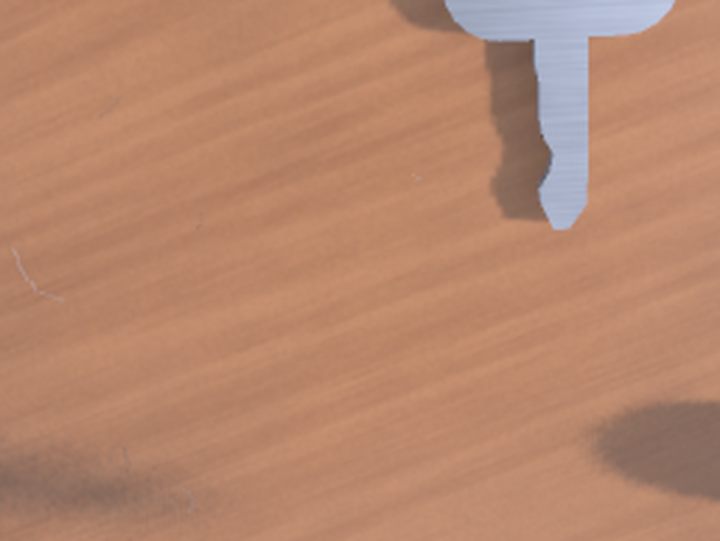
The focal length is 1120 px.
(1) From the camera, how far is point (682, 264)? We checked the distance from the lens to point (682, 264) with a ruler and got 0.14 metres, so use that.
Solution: 0.14 metres
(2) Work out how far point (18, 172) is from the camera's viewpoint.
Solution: 0.136 metres
